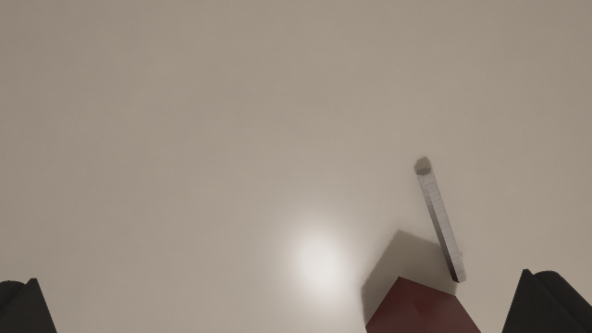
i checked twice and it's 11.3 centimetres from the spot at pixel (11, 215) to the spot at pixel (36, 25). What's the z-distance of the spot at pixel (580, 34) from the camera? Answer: That's 20.3 centimetres.
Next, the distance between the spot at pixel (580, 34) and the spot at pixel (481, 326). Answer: 21.3 centimetres
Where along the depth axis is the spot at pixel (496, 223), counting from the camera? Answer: 24.6 centimetres from the camera.
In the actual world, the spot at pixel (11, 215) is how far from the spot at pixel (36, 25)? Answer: That's given as 11.3 centimetres.
